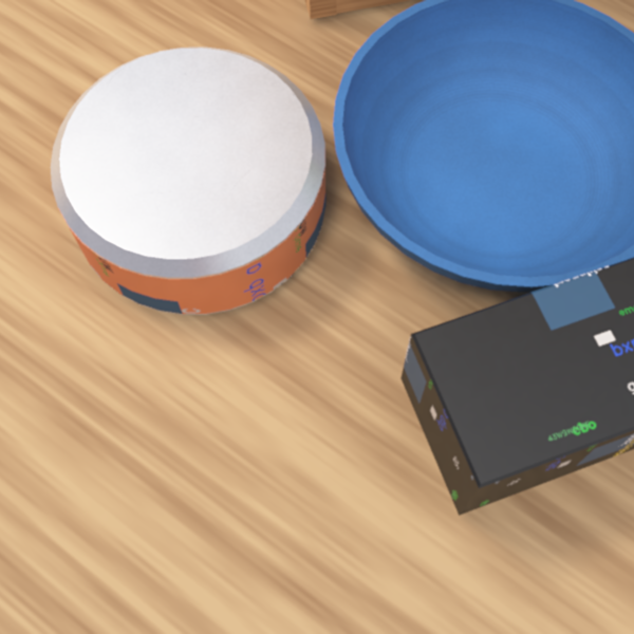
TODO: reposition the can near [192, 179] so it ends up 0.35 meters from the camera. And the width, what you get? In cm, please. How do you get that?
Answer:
Depth ≈ 26.0 cm
Endpoints: (52, 181), (324, 181)
Apparent size = 324 - 52 = 272 px
Focal length ≈ 860 px
Physical size = depth × apparent size / focal length = 26.0 × 272 / 860 = 8.2 cm
